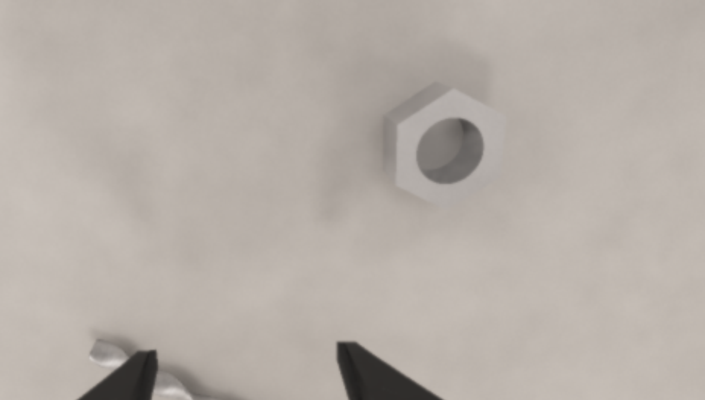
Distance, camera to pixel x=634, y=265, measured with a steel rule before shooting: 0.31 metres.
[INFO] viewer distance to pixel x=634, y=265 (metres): 0.31
